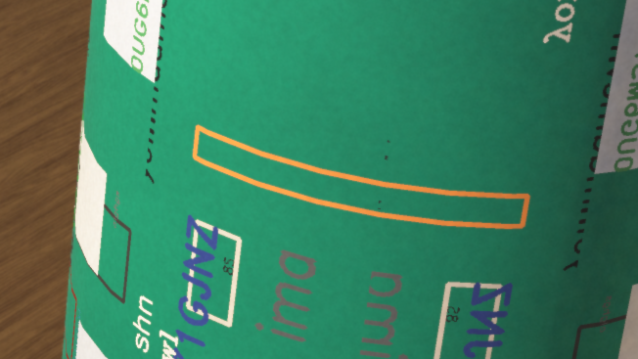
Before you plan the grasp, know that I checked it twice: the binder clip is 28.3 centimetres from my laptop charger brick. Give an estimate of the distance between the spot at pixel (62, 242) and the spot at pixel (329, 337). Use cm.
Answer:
186.5
